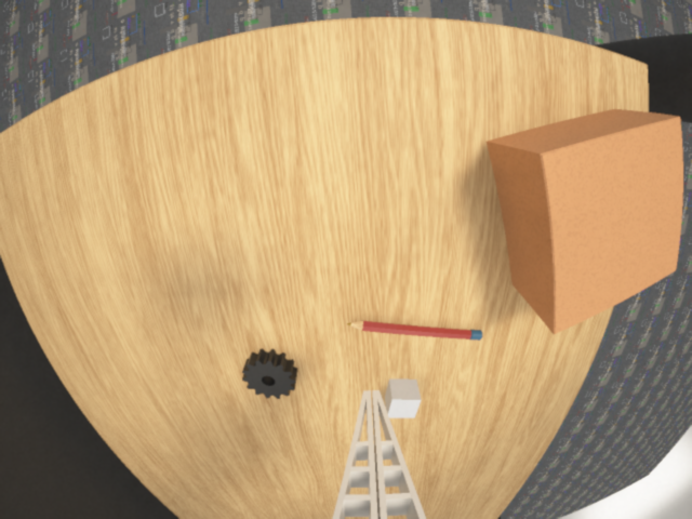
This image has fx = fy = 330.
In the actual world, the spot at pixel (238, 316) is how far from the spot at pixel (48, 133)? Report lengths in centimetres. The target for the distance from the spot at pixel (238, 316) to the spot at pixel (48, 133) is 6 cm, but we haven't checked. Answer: The 3D distance between the spot at pixel (238, 316) and the spot at pixel (48, 133) comes to 21.7 cm.
